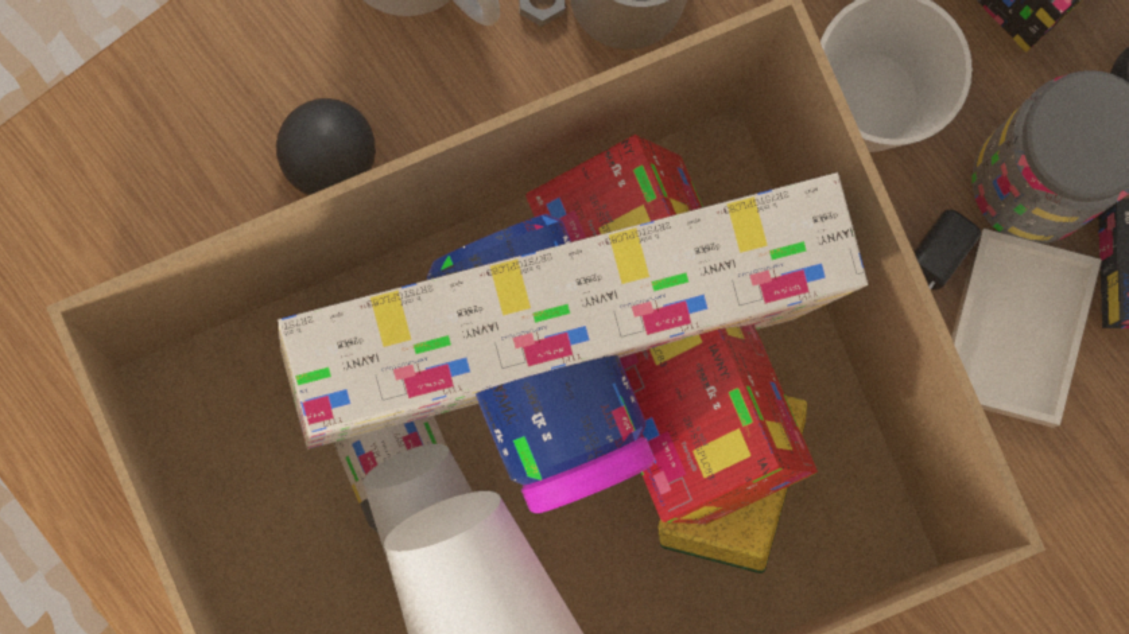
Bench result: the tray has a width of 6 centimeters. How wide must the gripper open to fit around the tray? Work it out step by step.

Actual size ≈ 6.0 cm (your figure)
No estimate is needed, so the answer is 6.0 cm.
